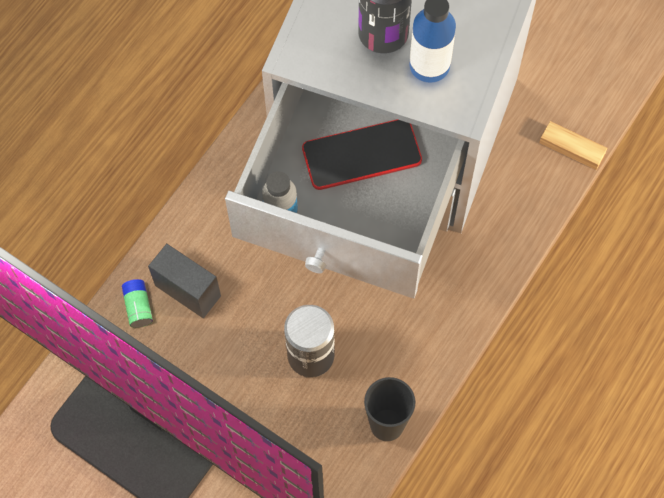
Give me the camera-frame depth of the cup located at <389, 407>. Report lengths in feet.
6 ft.
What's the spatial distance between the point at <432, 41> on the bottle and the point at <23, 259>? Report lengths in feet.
4.6 ft.
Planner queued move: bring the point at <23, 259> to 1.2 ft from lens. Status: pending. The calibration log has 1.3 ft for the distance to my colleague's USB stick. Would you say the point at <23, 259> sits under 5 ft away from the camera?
No.
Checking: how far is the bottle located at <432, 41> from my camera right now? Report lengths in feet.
5.3 ft.
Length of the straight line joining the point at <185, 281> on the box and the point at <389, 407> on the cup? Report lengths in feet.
1.1 ft.
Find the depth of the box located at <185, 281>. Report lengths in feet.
6 ft.
